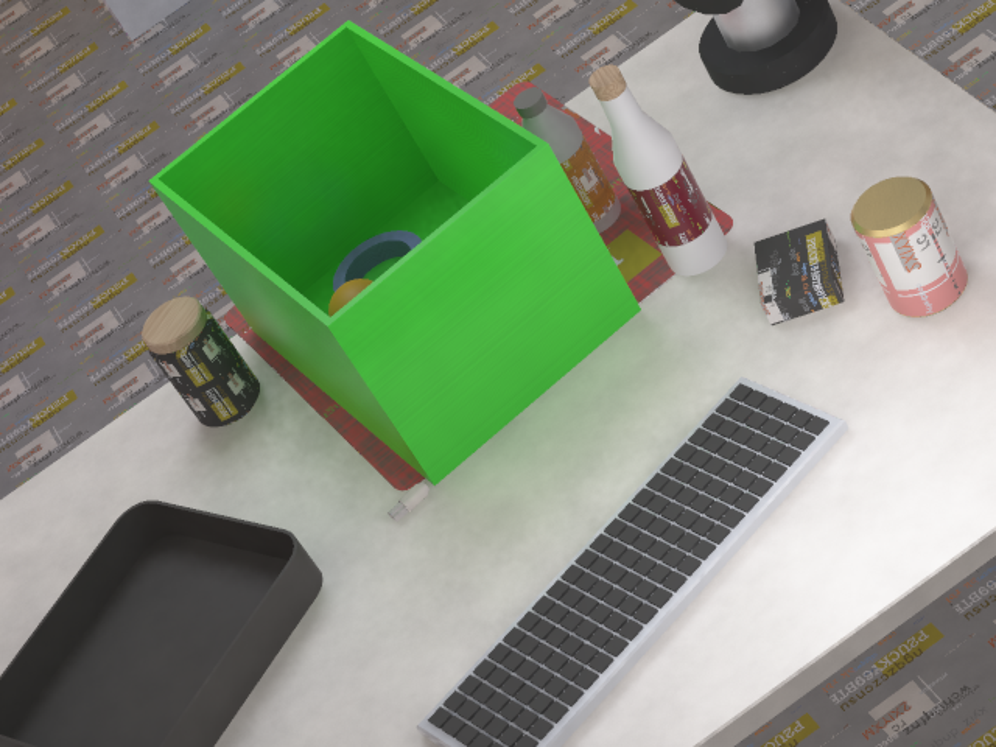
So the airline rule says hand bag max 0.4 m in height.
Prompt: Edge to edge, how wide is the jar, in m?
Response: 0.07 m

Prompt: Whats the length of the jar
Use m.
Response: 0.14 m

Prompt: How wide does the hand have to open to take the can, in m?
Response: 0.07 m

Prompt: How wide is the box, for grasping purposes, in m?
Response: 0.08 m

